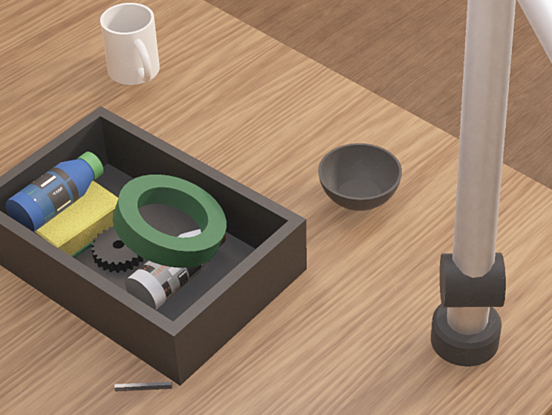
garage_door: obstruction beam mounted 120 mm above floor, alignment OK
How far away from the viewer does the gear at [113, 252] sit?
1345 mm

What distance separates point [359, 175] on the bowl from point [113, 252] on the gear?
298 mm

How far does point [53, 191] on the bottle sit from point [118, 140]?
124 mm

